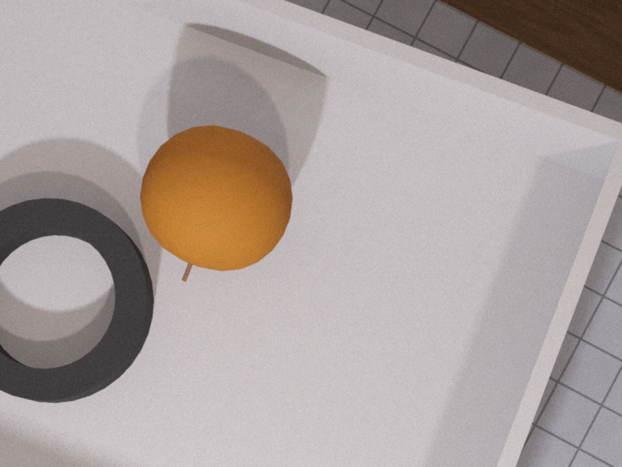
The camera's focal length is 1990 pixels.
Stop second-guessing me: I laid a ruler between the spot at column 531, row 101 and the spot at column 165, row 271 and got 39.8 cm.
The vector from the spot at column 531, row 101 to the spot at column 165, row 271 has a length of 39.8 cm.
